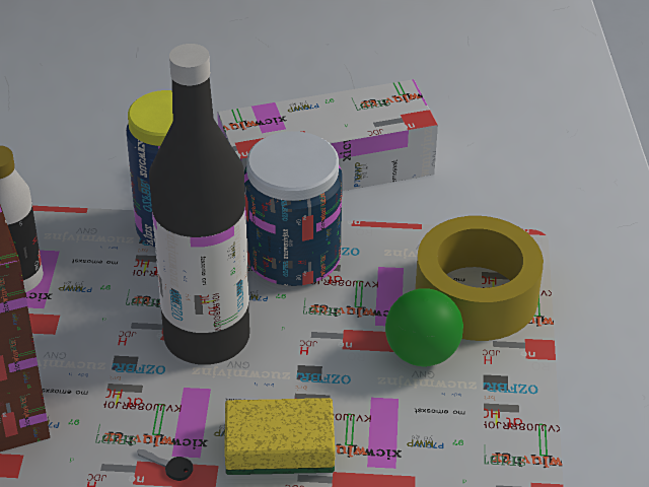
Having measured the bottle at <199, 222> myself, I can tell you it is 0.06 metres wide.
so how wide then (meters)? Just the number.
0.06

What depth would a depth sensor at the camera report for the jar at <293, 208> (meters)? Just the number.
1.11

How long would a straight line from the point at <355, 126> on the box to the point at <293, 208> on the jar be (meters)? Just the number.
0.14

